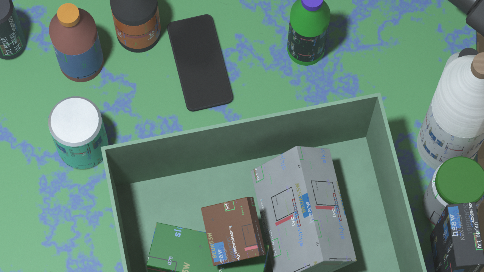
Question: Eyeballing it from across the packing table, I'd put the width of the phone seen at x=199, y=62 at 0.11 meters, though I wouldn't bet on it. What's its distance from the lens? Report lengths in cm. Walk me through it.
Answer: Actual size ≈ 7.0 cm
Edges: (177, 68), (223, 56)
Size in pixels = √((223 − 177)² + (68 − 56)²) = 48 px
Focal length ≈ 1340 px
Distance = focal length × actual size / size in pixels = 1340 × 7.0 / 48 = 195.4 cm
